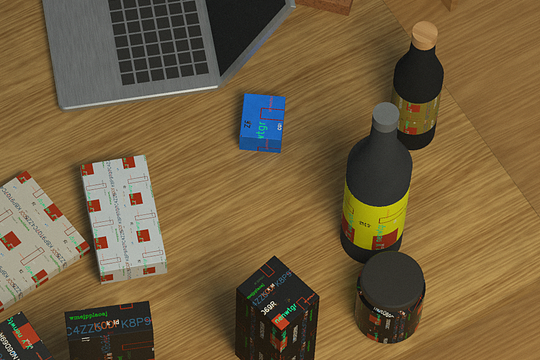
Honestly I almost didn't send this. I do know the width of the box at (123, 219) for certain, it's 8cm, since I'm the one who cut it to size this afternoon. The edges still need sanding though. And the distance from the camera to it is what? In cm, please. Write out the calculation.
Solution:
True span: about 8.0 cm (from the question)
Edge pixels: (90, 225), (156, 212)
Apparent span = sqrt((156 - 90)^2 + (225 - 212)^2) = 67 px
Focal length: about 2430 px
Distance = focal length * true span / apparent span = 2430 * 8.0 / 67 = 290.1 cm
